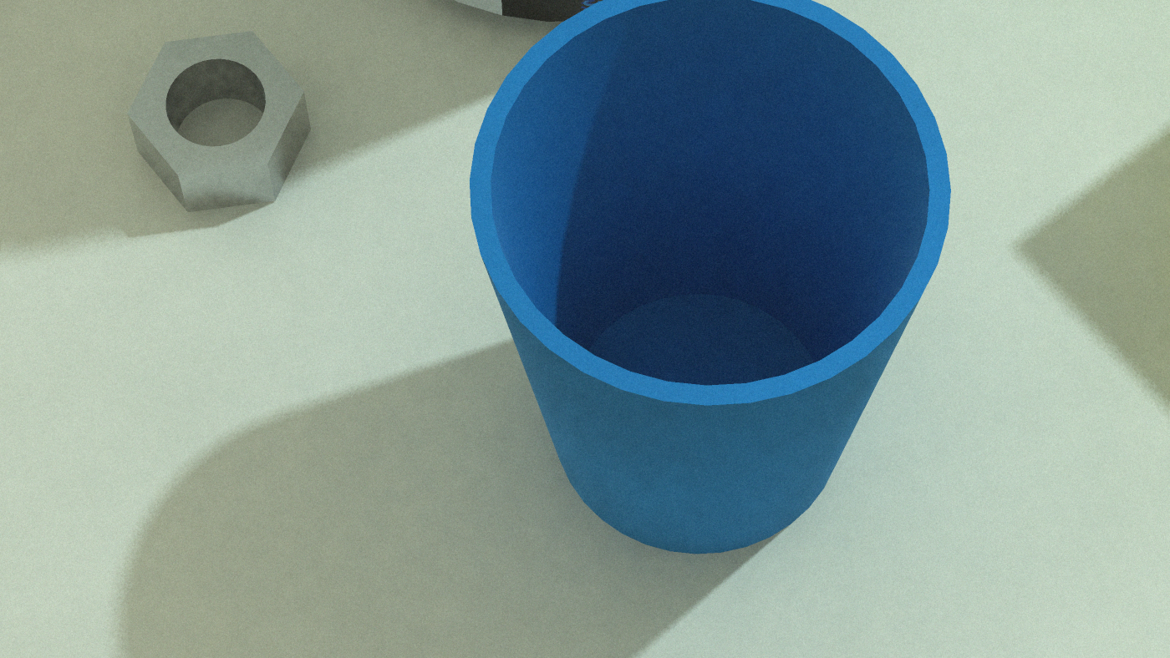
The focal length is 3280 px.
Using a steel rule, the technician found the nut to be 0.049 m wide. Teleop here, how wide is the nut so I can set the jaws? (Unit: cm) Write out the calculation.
Actual span = 4.9 cm (as stated)
So the width is 4.9 cm.
